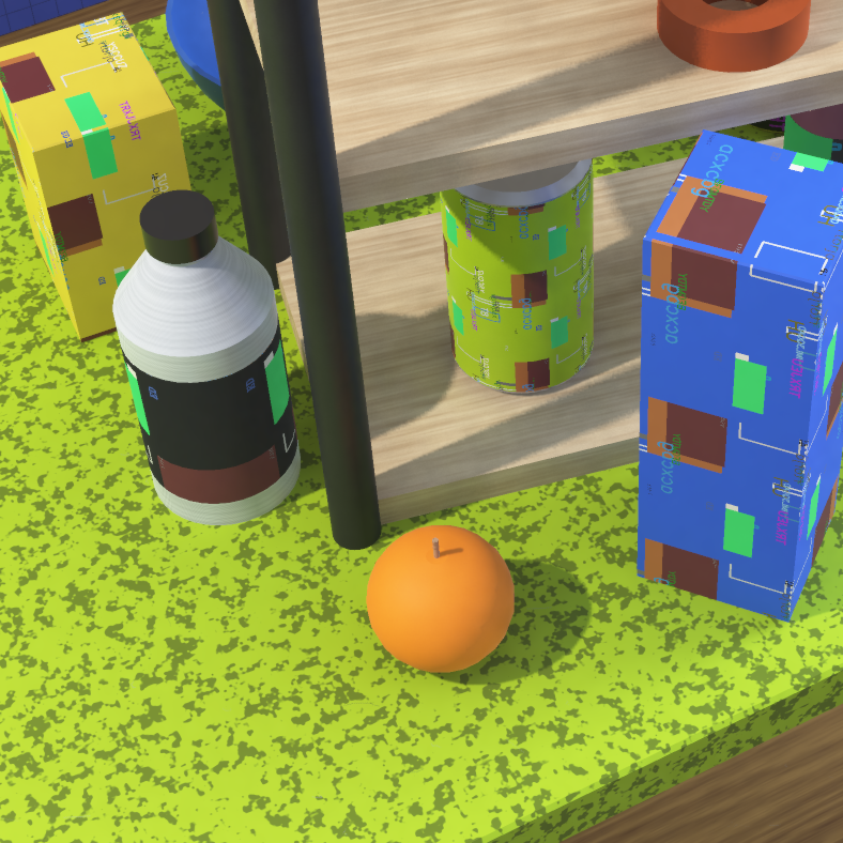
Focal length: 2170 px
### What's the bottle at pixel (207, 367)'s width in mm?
65mm.

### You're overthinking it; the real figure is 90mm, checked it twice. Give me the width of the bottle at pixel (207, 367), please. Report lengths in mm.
90mm.

